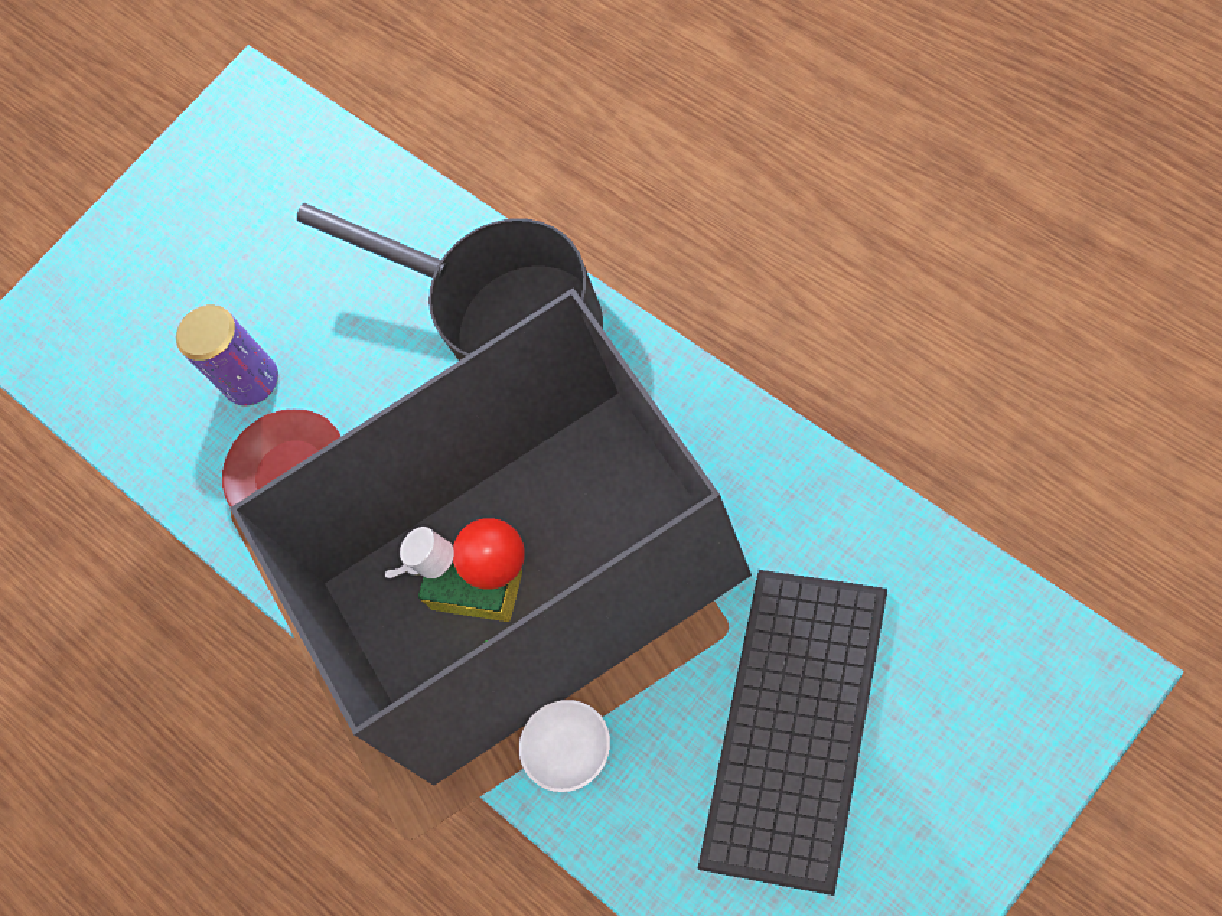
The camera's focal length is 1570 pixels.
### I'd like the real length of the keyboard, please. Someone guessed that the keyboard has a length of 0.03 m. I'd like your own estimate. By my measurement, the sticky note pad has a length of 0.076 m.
0.3 m

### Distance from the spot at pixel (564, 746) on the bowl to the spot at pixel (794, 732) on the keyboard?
0.23 m

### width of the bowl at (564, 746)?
0.09 m

